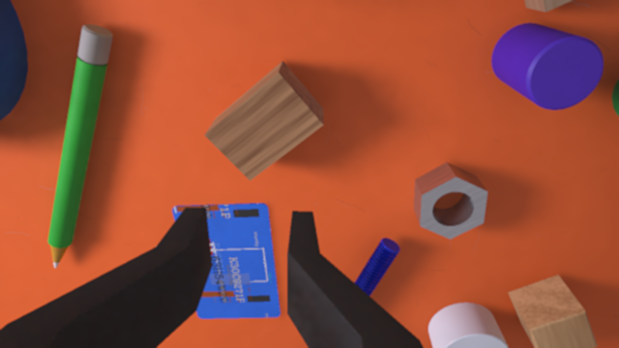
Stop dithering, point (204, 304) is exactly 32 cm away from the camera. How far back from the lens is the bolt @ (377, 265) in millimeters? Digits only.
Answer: 279
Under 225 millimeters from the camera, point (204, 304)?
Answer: No
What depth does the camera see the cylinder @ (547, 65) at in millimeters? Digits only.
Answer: 187
